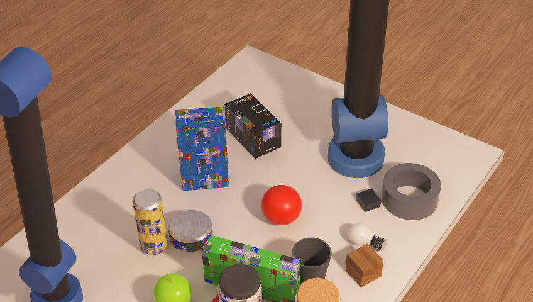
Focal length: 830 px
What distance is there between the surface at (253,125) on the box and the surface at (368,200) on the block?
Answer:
~0.29 m
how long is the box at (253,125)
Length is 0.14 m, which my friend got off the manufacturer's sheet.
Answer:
0.14 m
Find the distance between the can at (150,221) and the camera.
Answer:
~1.49 m
